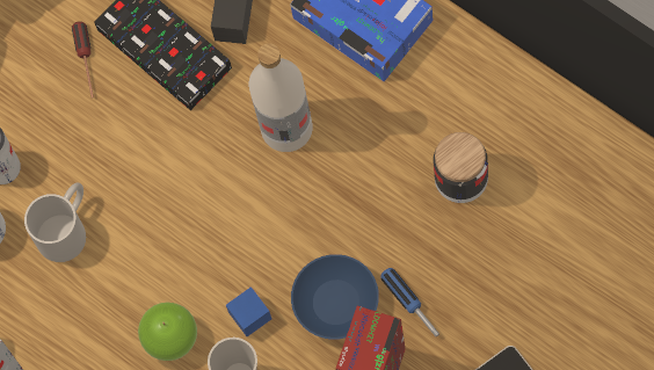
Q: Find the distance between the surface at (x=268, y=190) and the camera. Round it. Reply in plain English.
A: The camera depth at the surface at (x=268, y=190) is 3.8 m.
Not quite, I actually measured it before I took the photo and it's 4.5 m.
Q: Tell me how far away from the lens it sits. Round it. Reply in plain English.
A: The surface at (x=268, y=190) has a depth from the camera of 4.5 m.
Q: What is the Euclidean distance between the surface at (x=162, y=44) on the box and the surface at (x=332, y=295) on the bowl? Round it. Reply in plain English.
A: The 3D distance between the surface at (x=162, y=44) on the box and the surface at (x=332, y=295) on the bowl comes to 0.5 m.
